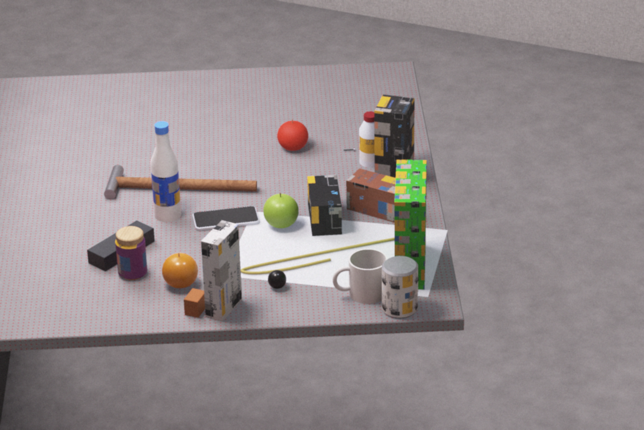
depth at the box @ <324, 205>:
4.25 m.
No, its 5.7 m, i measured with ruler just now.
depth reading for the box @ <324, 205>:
5.7 m.
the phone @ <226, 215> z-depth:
5.84 m.
